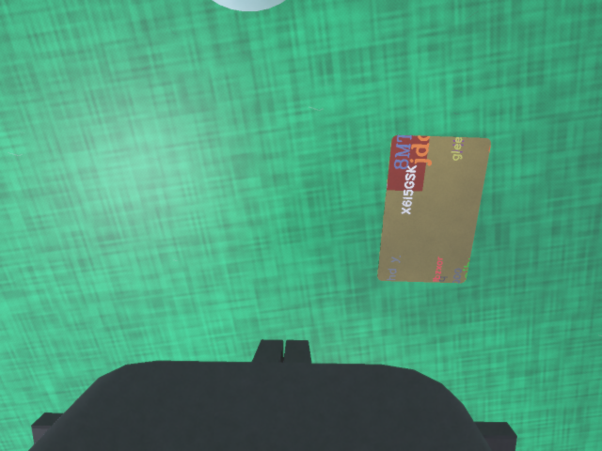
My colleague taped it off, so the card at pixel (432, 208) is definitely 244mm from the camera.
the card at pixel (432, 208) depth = 244mm
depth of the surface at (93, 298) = 263mm
